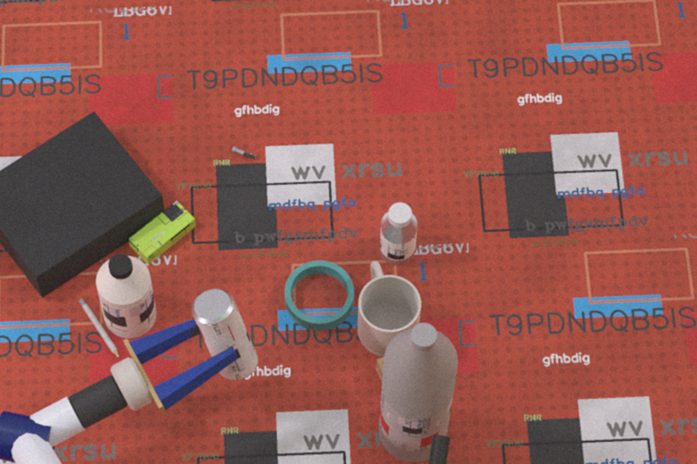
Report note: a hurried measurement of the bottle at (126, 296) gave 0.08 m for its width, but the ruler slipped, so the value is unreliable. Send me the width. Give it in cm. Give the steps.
Distance from the camera ≈ 266.8 cm
Opposite edges: (100, 301), (152, 290)
Size in pixels = sqrt((152 - 100)^2 + (301 - 290)^2) = 53 px
Focal length ≈ 2100 px
Physical size = distance from the camera * size in pixels / focal length = 266.8 * 53 / 2100 = 6.7 cm
